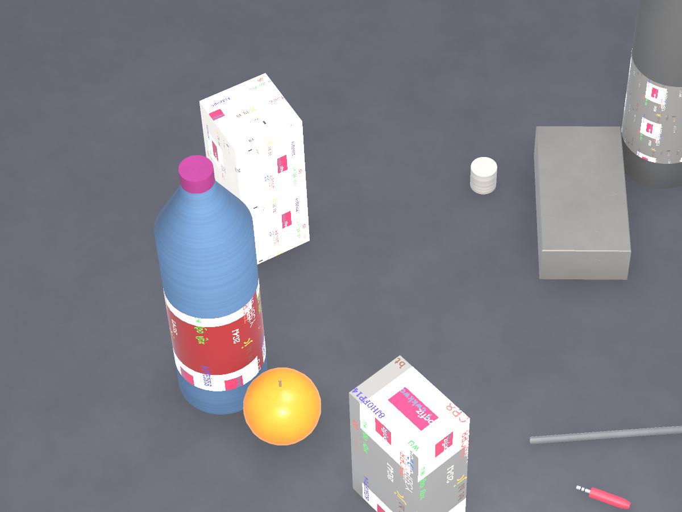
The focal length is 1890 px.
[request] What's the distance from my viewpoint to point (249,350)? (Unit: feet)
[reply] The distance between the lens and point (249,350) is 5.8 feet.
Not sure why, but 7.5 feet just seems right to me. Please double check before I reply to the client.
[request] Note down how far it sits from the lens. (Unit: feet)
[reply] The range from the camera to point (249,350) is 5.8 feet.
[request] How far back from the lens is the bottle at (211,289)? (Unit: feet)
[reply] Relative to the camera, the bottle at (211,289) sits at a depth of 5.5 feet.
